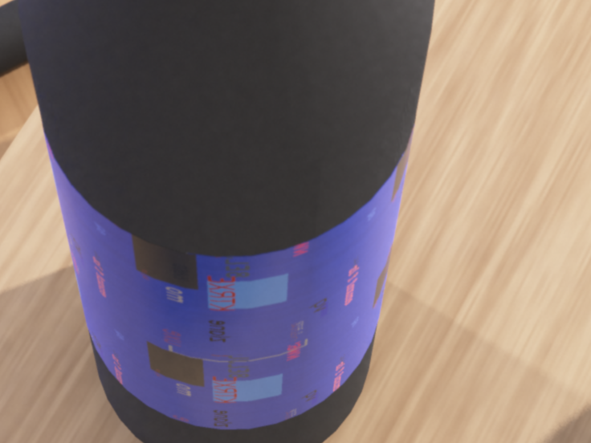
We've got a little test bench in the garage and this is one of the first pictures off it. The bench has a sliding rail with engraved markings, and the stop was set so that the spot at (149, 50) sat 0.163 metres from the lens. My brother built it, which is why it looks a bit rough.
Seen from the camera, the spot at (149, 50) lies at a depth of 0.163 metres.
